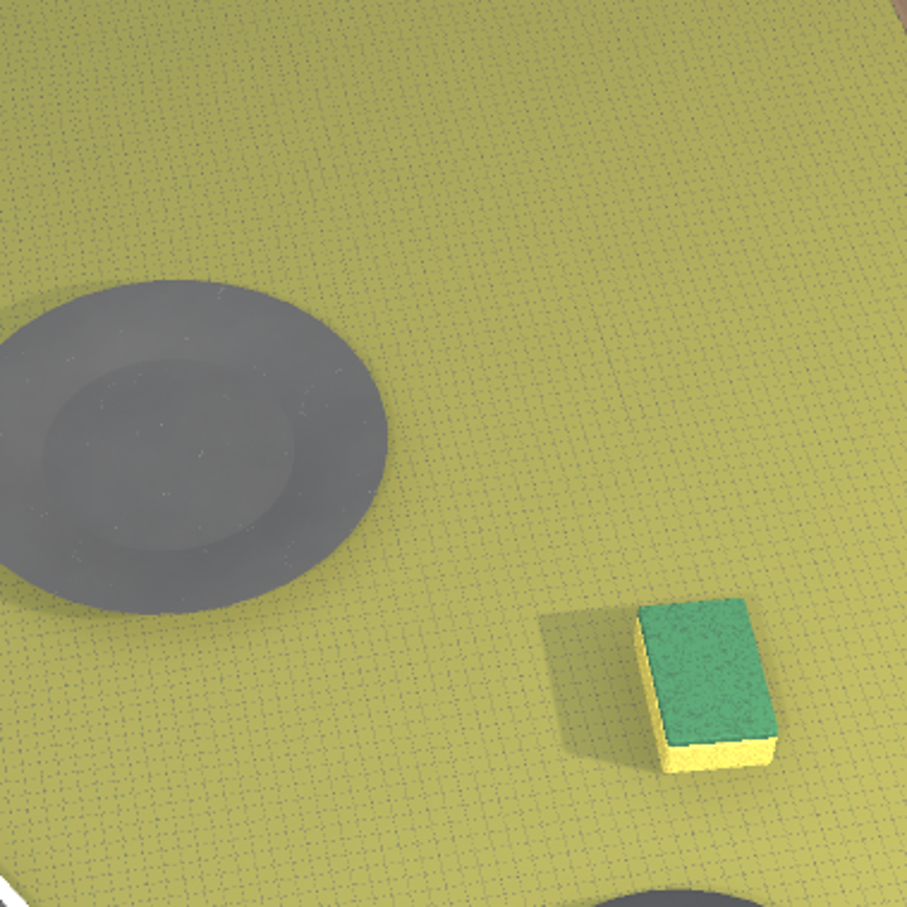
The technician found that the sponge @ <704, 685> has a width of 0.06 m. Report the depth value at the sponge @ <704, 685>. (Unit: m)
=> The camera is 1.25 m from the sponge @ <704, 685>.
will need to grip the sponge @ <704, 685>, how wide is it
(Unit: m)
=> Using the given value, 0.06 m.
